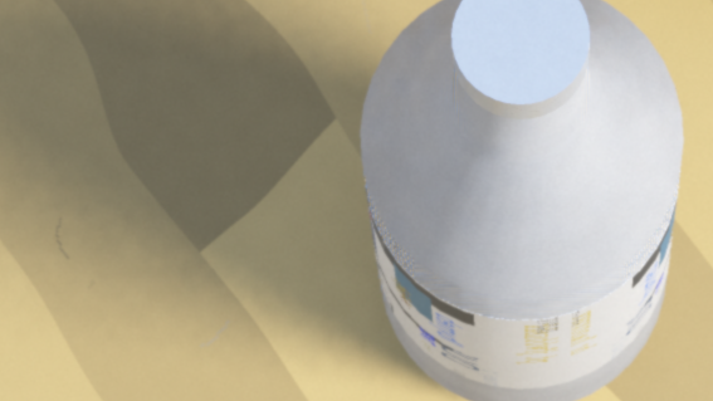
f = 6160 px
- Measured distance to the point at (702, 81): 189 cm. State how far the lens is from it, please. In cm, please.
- 189 cm.
